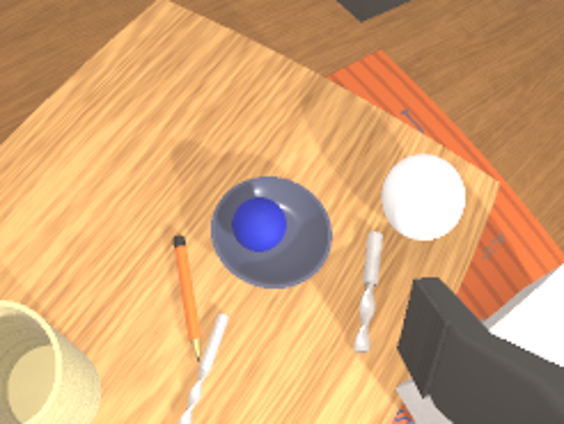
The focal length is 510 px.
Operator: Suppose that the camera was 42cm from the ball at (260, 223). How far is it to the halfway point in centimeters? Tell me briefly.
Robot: Going by the figure you gave, it's 21cm.
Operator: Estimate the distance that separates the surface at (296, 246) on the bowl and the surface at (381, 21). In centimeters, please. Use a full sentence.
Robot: The Euclidean distance from the surface at (296, 246) on the bowl to the surface at (381, 21) measures 146.5cm.
